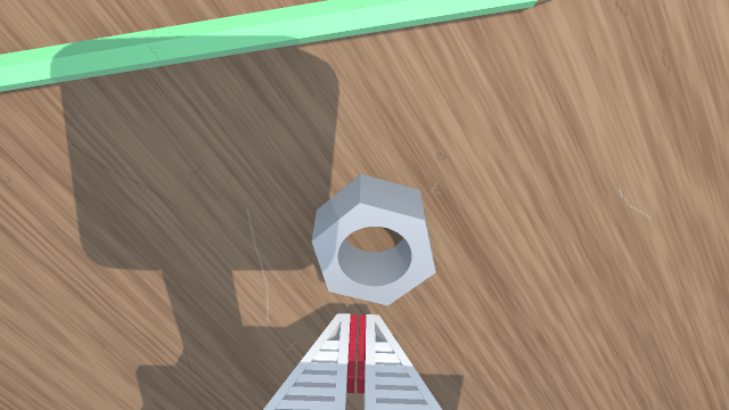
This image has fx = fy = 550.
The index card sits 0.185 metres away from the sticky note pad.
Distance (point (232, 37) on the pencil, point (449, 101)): 0.047 metres
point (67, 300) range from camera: 0.149 metres
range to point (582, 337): 0.155 metres
